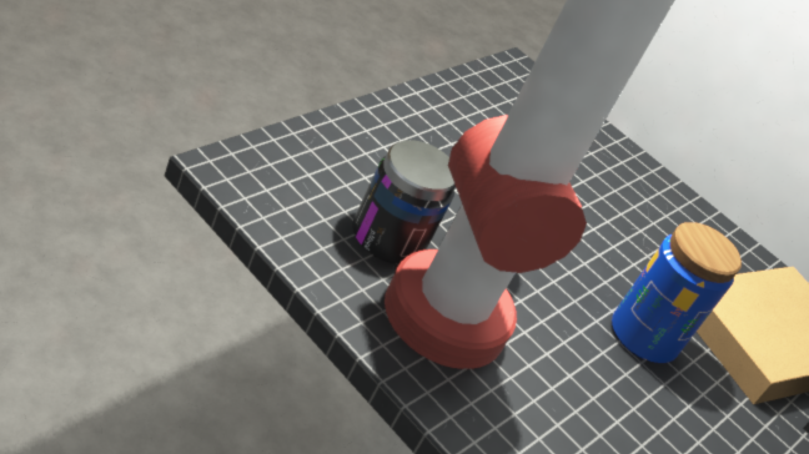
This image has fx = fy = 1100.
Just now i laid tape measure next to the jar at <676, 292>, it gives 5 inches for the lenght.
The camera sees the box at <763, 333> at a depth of 39 inches.
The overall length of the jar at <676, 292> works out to 5 inches.
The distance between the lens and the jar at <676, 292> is 36 inches.
